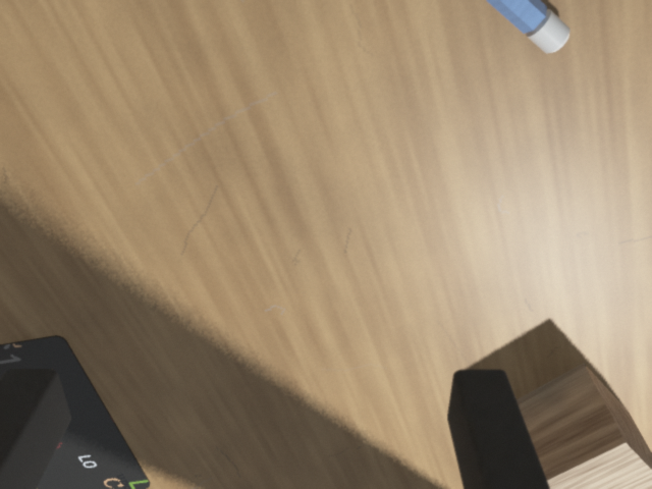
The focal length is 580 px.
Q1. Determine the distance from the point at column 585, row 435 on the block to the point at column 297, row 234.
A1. 0.114 m

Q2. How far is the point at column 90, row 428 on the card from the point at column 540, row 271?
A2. 0.176 m

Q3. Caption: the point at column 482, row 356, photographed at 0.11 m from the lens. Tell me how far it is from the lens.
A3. 0.11 m

